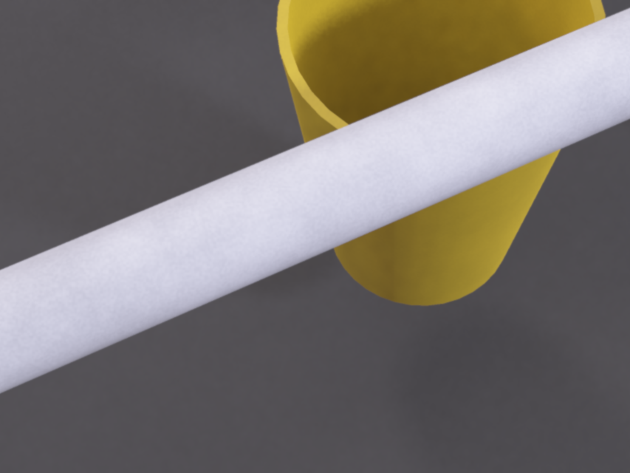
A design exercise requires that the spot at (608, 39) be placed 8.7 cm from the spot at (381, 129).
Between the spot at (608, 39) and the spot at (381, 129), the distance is 6.2 cm.
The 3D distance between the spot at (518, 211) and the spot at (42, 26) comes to 25.6 cm.
